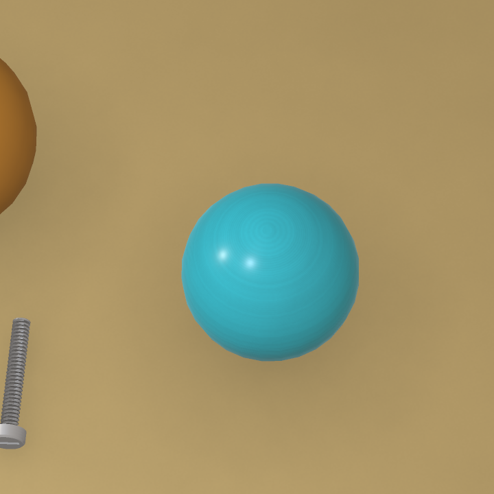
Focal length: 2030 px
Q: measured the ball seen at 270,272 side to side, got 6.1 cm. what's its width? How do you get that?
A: Actual size: about 6.1 cm (given)
So the width is 6.1 cm.
